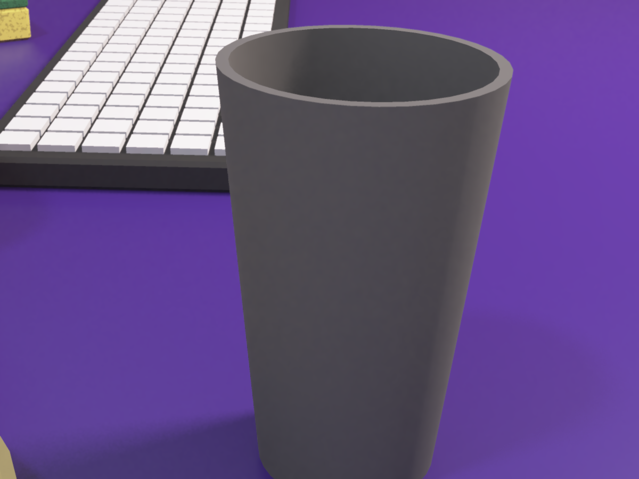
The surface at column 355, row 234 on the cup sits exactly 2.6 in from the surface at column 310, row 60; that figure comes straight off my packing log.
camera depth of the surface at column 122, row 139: 18.6 in
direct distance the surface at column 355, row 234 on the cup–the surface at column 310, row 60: 2.6 in
